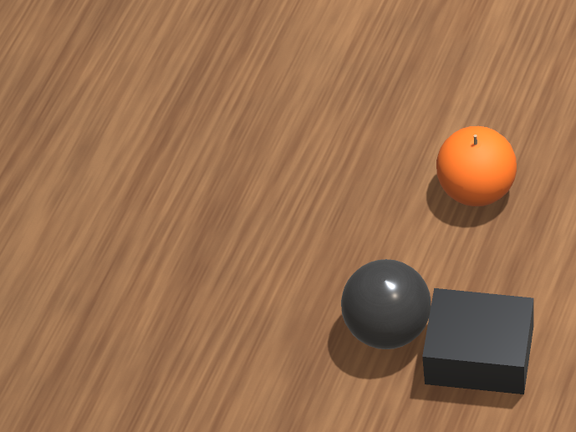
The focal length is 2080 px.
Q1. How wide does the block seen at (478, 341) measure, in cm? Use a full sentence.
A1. Width-wise, the block seen at (478, 341) comes in at 8 centimetres.

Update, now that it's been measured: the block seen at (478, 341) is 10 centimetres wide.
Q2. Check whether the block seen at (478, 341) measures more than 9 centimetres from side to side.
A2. yes

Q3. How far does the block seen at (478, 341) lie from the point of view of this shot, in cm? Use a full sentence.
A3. The block seen at (478, 341) sits 200 centimetres from the camera.

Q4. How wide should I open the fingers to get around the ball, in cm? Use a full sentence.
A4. The width of the ball is 9 centimetres.

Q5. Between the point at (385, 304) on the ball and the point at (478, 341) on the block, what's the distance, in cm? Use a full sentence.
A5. Taking depth into account, the point at (385, 304) on the ball and the point at (478, 341) on the block are 10 centimetres apart.

